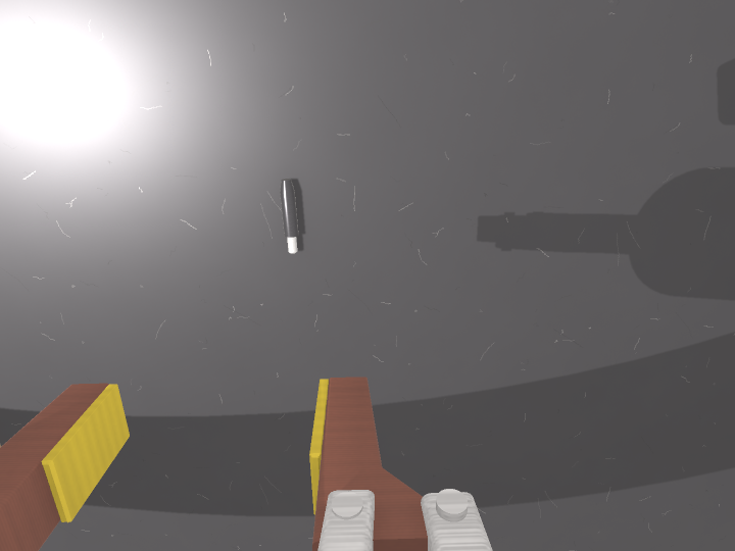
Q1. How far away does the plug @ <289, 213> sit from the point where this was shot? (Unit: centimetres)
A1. 27.1

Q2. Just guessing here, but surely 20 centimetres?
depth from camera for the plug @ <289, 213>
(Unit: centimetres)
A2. 27.1

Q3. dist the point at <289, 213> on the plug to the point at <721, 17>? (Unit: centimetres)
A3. 25.4

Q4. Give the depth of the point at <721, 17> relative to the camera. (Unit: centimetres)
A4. 24.5

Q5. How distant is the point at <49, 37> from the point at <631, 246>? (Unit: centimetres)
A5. 35.1

